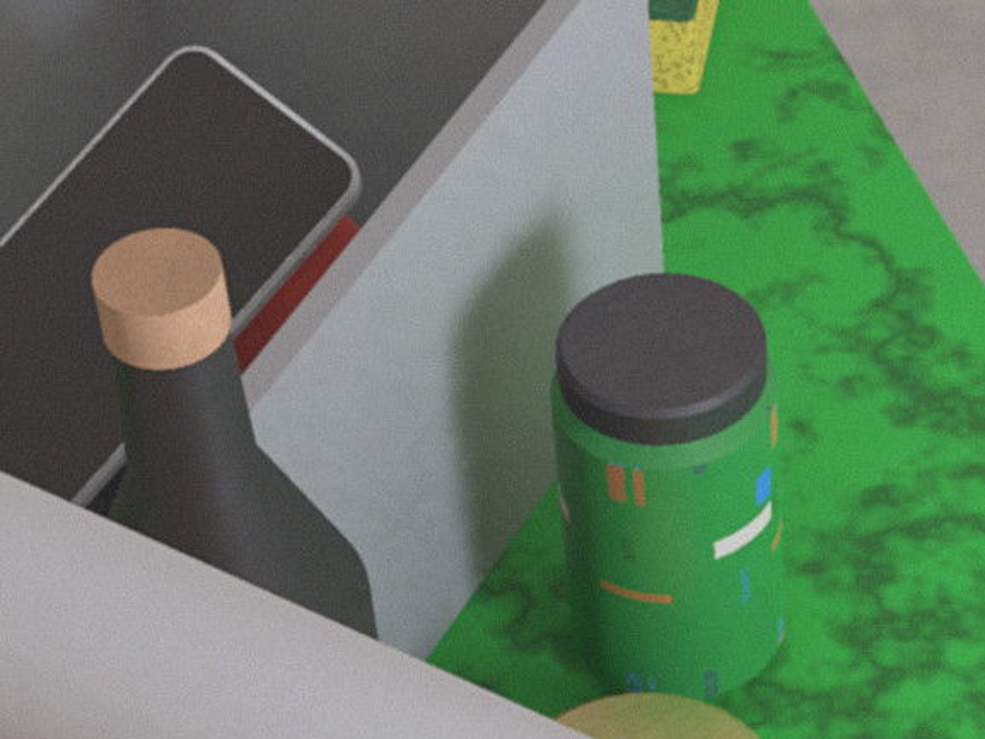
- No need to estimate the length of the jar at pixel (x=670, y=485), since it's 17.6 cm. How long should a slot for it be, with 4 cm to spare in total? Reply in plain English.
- Going by the figure you gave, it's 21.6 cm.
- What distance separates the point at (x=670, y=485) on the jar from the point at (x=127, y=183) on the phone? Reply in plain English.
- The point at (x=670, y=485) on the jar and the point at (x=127, y=183) on the phone are 24.2 cm apart.
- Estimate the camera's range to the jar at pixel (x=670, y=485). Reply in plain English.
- The camera sees the jar at pixel (x=670, y=485) at a depth of 145.1 cm.
